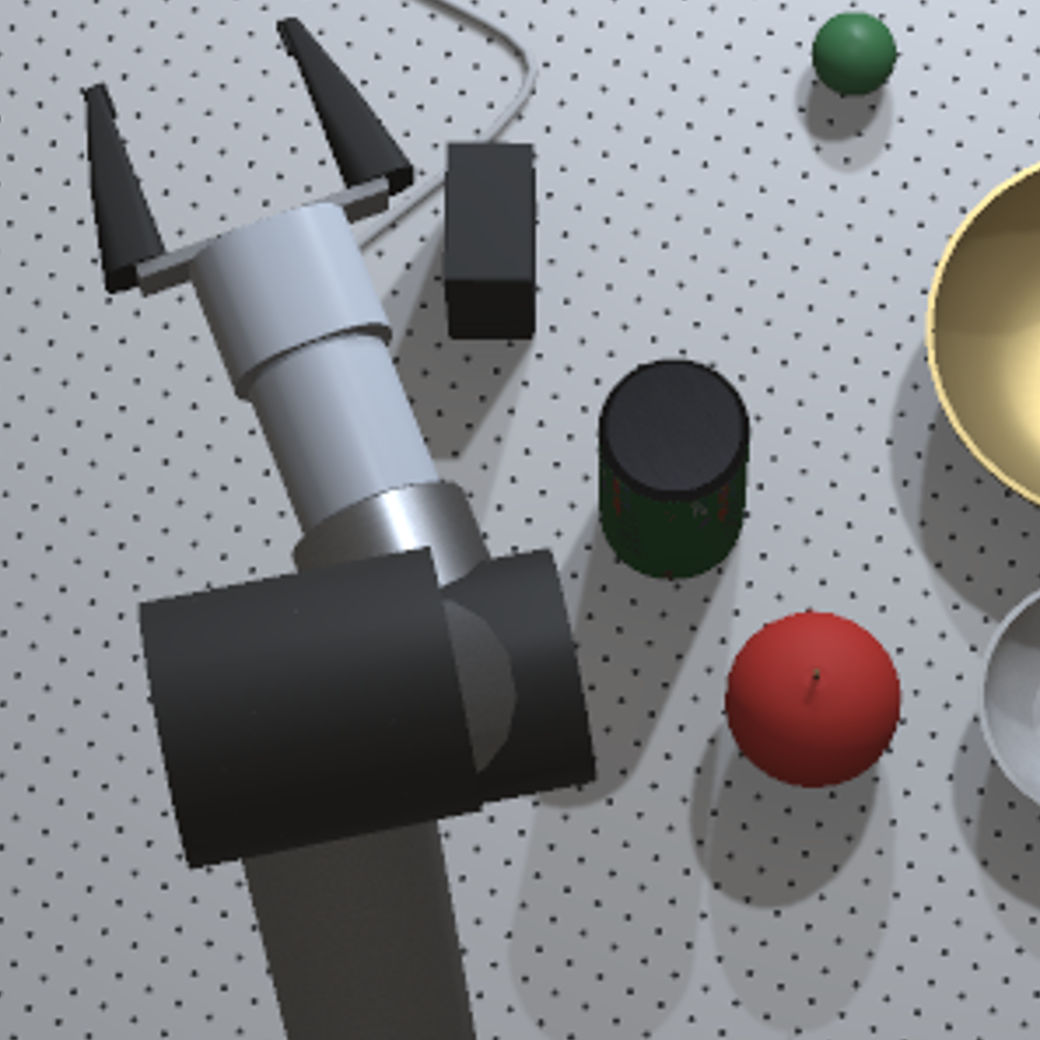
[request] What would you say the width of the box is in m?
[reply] ~0.04 m
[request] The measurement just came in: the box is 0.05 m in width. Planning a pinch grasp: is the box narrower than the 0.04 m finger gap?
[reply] no
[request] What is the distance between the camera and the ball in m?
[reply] ~2.8 m
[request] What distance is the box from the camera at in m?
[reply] ~2.71 m
